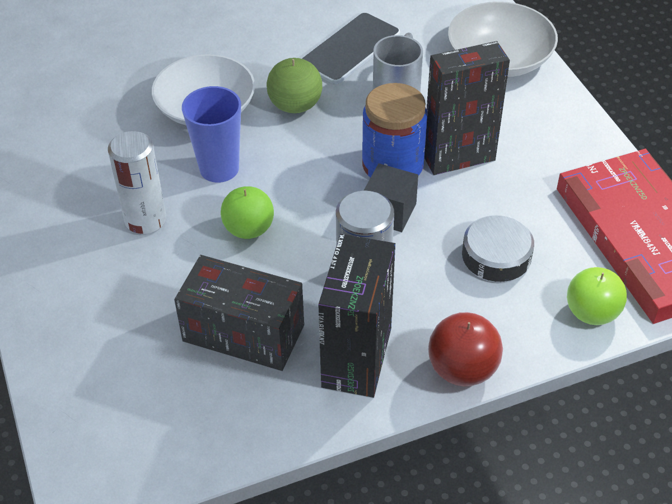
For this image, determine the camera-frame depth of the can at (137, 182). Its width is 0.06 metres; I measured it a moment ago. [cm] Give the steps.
Actual size ≈ 6.0 cm (from the question)
Edges: (116, 186), (159, 178)
Size in pixels = √((159 - 116)² + (186 - 178)²) = 44 px
Focal length ≈ 1080 px
Distance from the camera = focal length × actual size / size in pixels = 1080 × 6.0 / 44 = 147.3 cm
